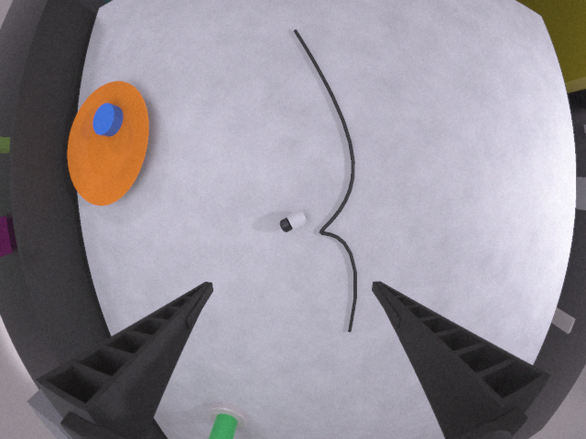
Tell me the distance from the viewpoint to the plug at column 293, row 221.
Looks like 31.9 cm.
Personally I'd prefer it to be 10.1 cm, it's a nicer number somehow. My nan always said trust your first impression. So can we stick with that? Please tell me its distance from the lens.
About 31.9 cm from the camera.
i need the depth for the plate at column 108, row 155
Looks like 33.2 cm.
